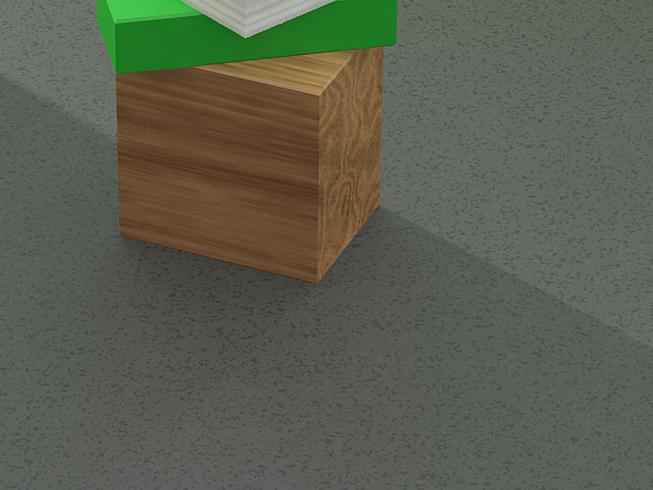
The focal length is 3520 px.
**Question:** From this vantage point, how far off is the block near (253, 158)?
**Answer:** The block near (253, 158) has a depth from the camera of 1.32 m.

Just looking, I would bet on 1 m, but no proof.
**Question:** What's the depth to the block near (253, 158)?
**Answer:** The depth of the block near (253, 158) is 1.32 m.

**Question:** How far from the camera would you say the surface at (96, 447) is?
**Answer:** The surface at (96, 447) sits 1.25 m from the camera.

